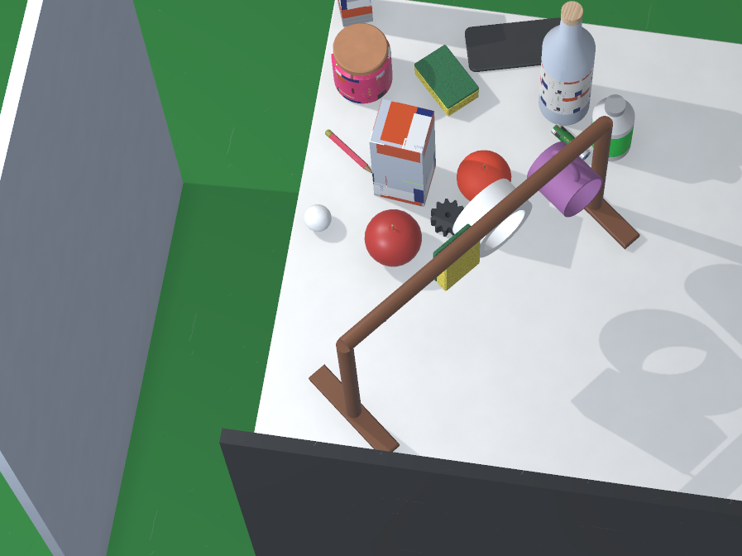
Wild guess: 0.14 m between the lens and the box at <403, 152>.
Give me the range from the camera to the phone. 3.67 m
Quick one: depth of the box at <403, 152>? 3.41 m
